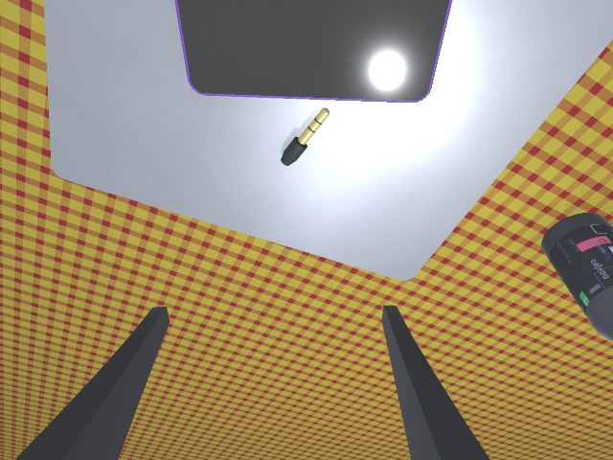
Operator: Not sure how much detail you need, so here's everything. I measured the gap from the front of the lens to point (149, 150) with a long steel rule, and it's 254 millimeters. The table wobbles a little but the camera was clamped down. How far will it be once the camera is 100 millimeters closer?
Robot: 154 millimeters
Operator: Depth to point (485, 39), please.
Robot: 207 millimeters
